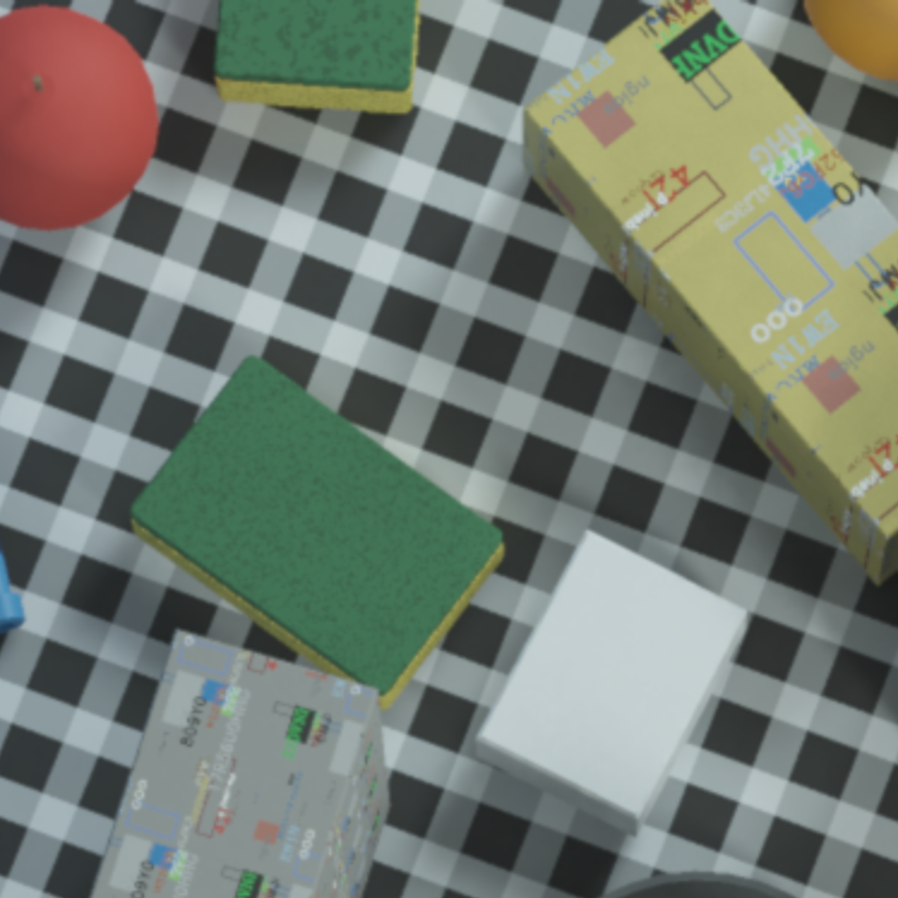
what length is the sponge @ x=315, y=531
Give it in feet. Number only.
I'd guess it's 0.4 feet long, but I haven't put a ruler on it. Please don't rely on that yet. 0.3
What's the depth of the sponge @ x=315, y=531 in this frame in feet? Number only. 7.7
